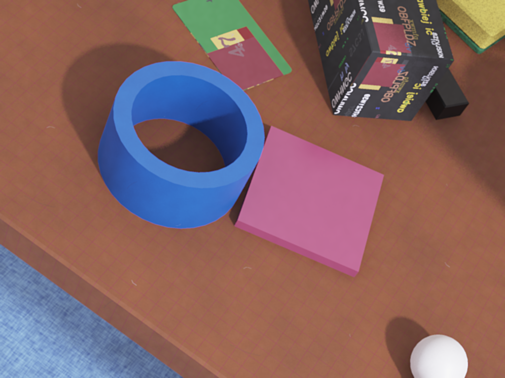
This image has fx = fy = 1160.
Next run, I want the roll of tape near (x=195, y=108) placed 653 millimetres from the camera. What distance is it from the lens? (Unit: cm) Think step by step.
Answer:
Real size ≈ 9.5 cm
Edge pixels: (109, 116), (250, 174)
Size in pixels = √((250 − 109)² + (174 − 116)²) = 152 px
Distance from the camera = focal length × real size ÷ size in pixels = 1160 × 9.5 ÷ 152 = 72.5 cm
